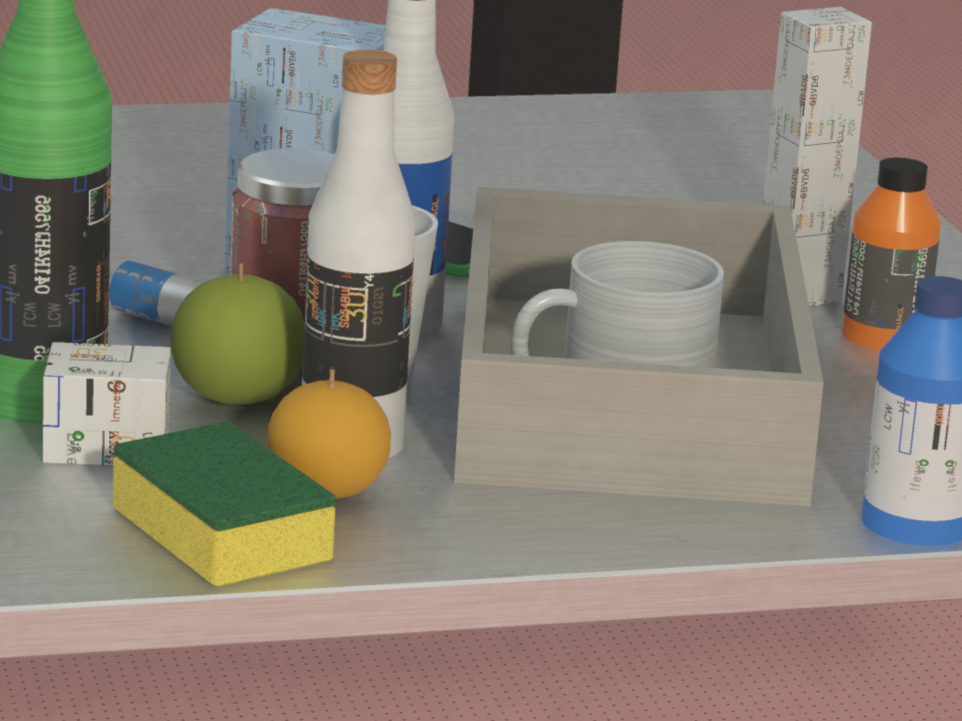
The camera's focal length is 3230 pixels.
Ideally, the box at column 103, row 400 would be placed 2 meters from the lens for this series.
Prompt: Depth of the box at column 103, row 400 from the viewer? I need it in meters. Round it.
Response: 1.8 meters.

